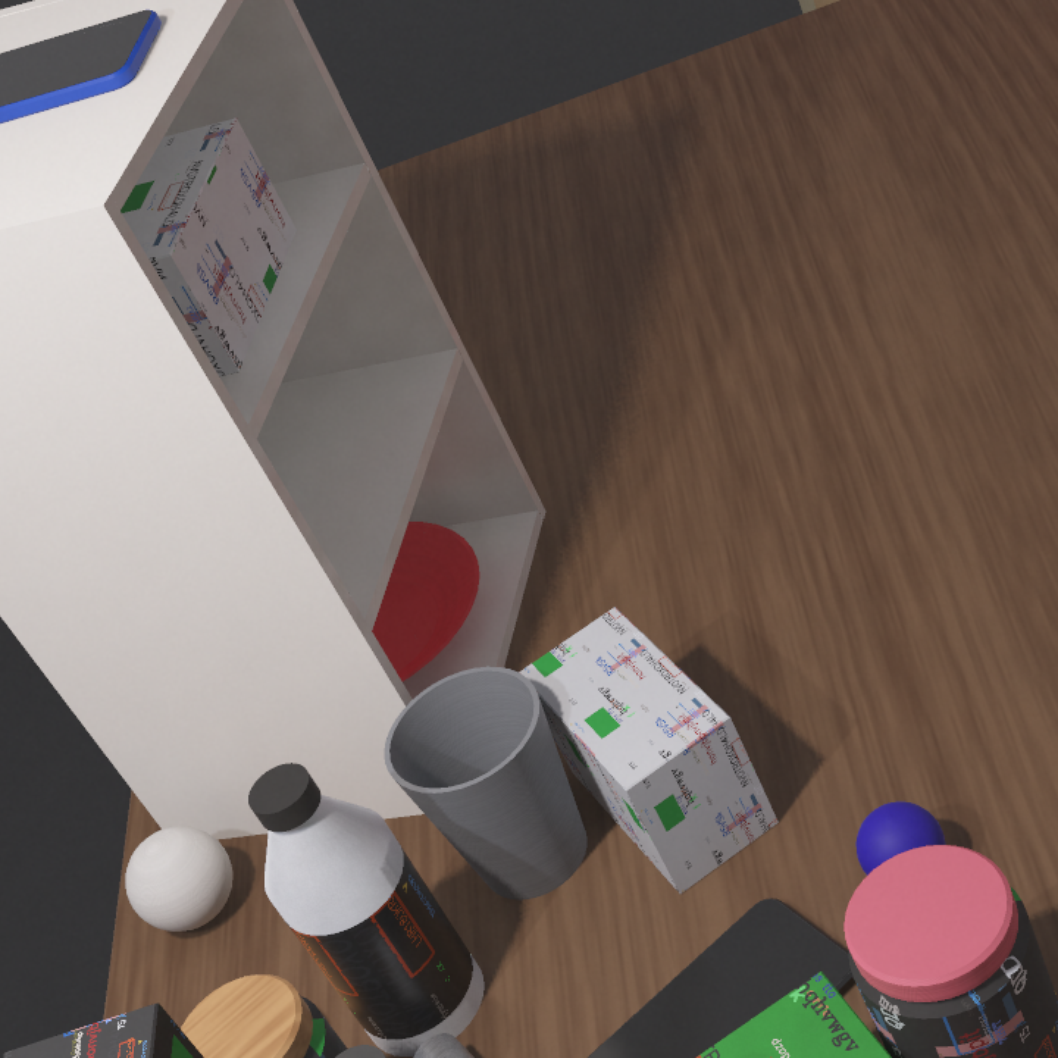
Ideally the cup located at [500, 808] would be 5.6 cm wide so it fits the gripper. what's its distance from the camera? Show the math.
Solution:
Actual size ~ 7.3 cm
Edges: (422, 811), (561, 762)
Apparent size = sqrt((561 - 422)**2 + (811 - 762)**2) = 147 px
Focal length ~ 2030 px
Depth = focal length * actual size / apparent size = 2030 * 7.3 / 147 = 100.8 cm
